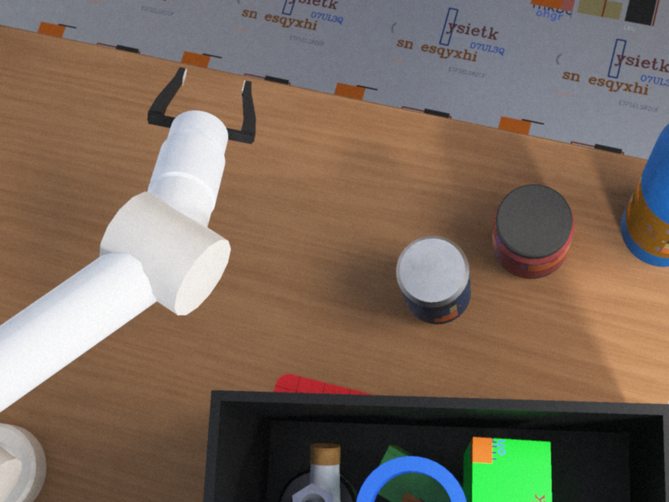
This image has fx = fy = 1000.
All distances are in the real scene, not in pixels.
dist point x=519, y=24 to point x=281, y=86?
About 1075 mm
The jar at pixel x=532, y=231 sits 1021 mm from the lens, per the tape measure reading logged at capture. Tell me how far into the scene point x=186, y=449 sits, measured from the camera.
About 1117 mm
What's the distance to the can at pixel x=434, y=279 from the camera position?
About 1010 mm
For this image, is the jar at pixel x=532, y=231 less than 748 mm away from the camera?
No
